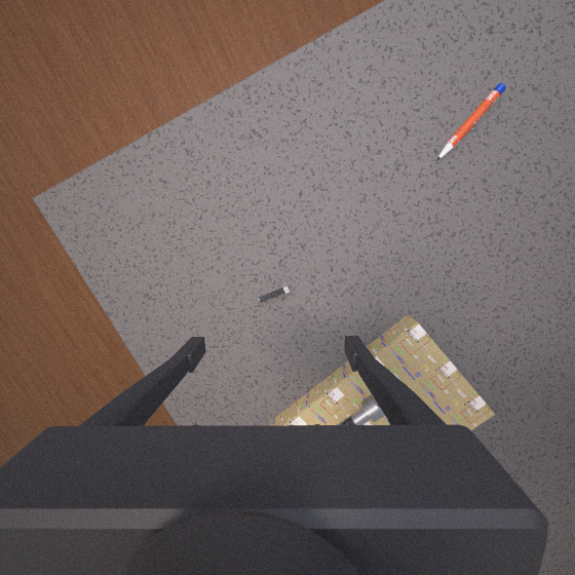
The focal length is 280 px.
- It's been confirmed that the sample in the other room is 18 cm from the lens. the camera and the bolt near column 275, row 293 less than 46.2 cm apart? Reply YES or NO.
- YES
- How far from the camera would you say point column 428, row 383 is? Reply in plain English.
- It's roughly 32.3 cm from the lens.
